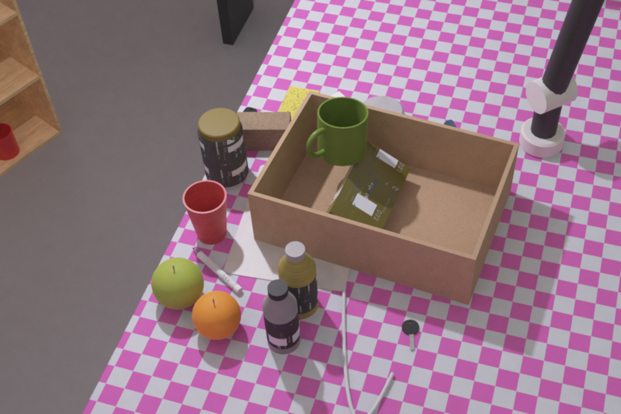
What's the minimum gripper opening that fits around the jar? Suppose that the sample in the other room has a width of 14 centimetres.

8 centimetres

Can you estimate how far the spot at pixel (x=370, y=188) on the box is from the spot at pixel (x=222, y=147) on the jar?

26 centimetres

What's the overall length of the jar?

14 centimetres

